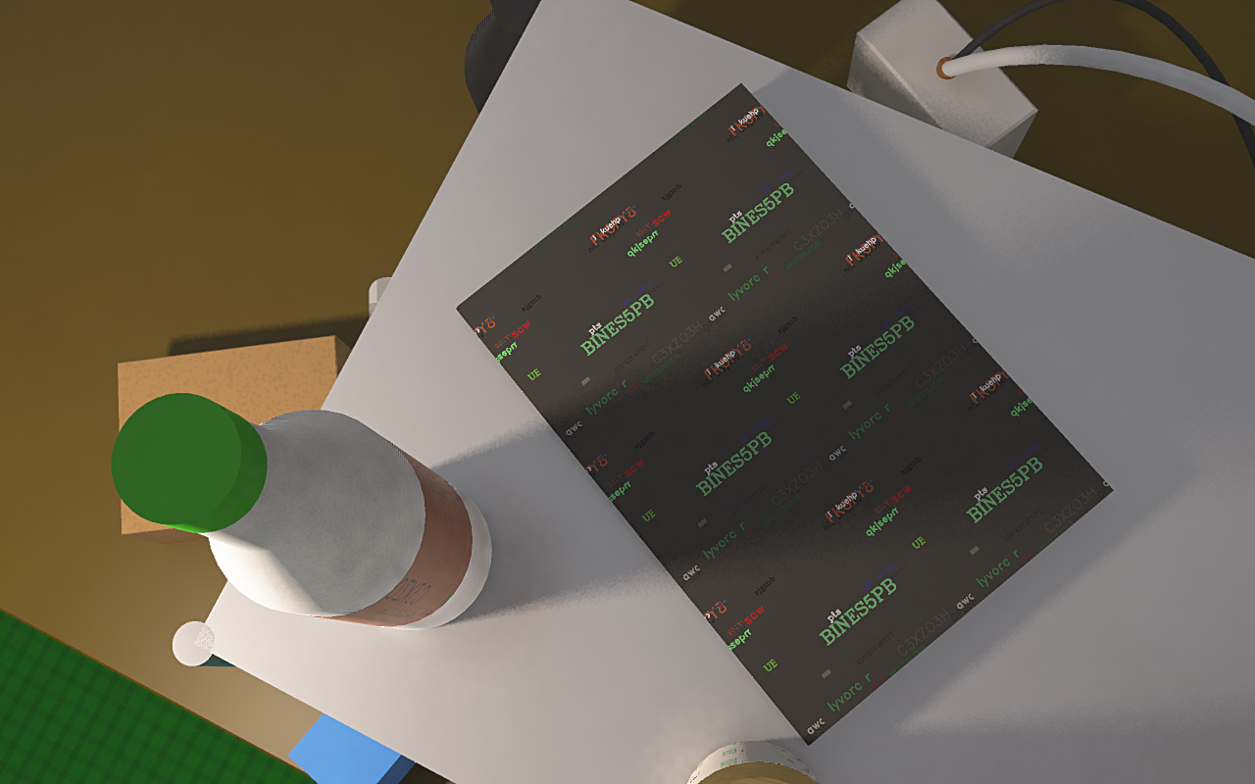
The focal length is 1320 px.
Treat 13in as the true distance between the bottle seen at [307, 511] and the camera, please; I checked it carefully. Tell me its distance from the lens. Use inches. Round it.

13in.

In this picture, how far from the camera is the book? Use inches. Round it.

Roughly 19in.

